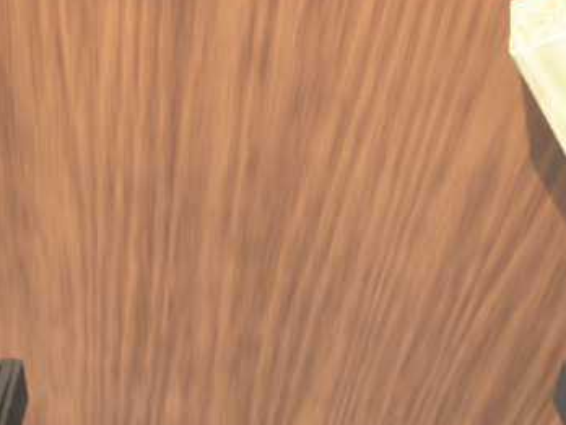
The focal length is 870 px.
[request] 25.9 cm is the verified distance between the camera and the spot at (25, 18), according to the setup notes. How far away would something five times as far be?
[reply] 129.5 cm
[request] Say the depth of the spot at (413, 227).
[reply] 28.2 cm
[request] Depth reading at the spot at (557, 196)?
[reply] 26.3 cm
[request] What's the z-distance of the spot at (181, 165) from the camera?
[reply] 28.5 cm
